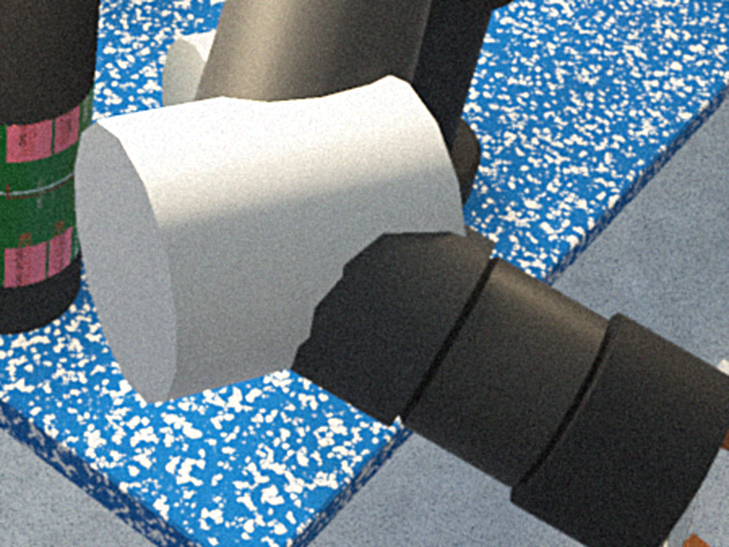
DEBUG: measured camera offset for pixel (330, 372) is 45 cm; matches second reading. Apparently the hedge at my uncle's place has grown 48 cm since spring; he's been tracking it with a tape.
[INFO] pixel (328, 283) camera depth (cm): 43.7
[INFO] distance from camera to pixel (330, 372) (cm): 45
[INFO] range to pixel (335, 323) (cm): 44
